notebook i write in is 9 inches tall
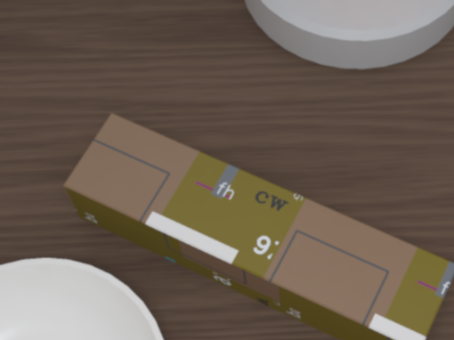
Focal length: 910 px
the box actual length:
7 inches
